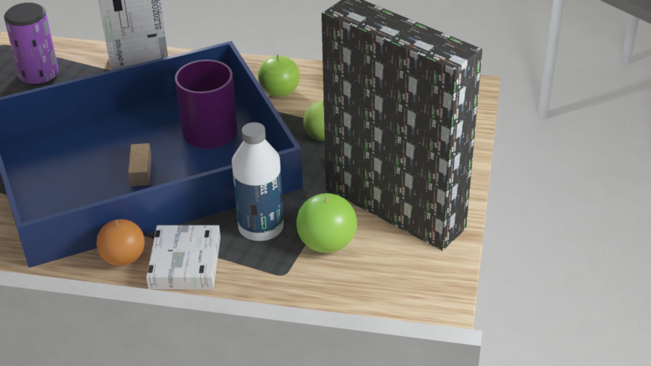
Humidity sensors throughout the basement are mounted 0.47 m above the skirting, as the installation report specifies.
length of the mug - 0.13 m
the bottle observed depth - 1.44 m
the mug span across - 0.08 m
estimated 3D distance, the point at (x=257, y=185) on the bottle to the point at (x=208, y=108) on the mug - 0.22 m
